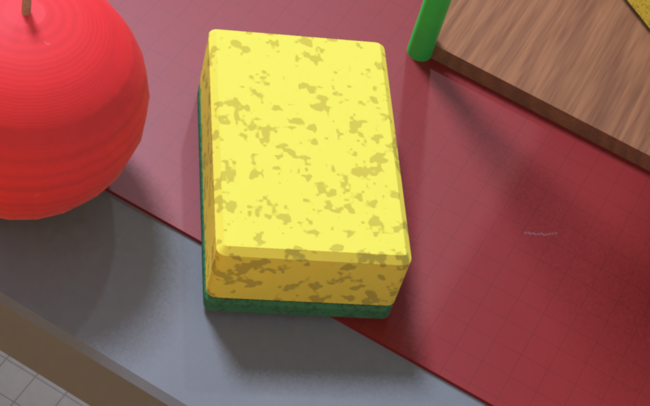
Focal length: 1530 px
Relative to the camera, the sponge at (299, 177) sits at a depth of 43.8 centimeters.
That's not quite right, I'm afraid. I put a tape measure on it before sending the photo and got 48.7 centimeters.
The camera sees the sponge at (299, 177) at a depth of 48.7 centimeters.
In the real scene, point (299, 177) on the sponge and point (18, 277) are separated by 9.5 centimeters, point to point.
